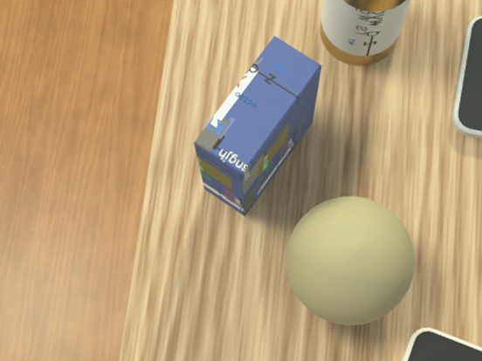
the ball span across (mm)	64
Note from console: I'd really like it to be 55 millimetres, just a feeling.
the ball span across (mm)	64
